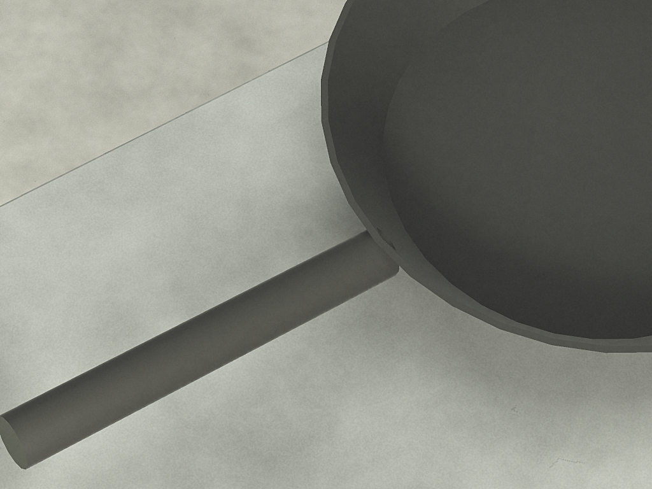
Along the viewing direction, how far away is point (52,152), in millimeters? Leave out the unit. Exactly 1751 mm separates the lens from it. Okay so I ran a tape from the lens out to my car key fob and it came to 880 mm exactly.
1751
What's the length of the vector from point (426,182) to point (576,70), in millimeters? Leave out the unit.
91
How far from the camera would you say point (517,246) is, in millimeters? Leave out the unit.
786
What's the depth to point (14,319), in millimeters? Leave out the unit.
775
